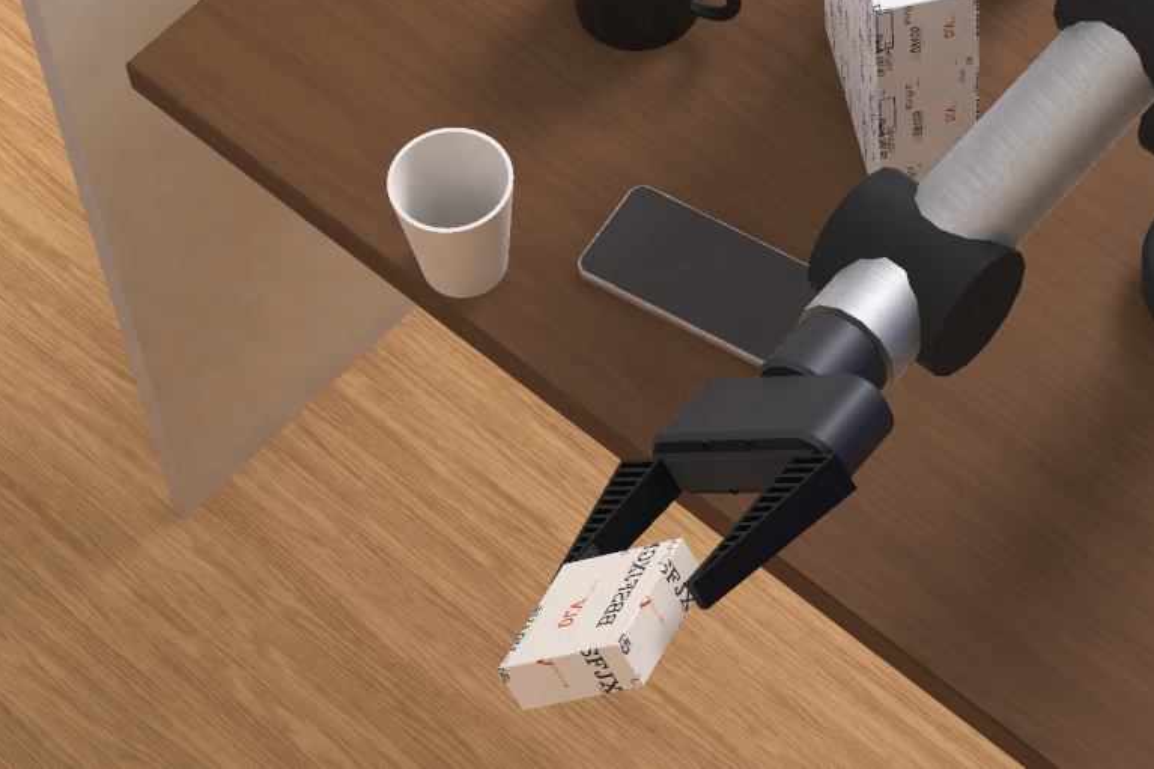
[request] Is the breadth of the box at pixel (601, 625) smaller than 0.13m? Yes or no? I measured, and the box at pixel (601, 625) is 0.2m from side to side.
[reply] no
